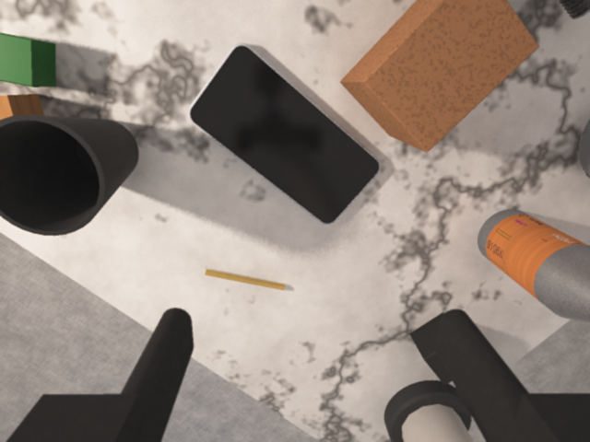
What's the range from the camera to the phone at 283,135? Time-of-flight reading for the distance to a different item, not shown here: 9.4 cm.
about 30.4 cm
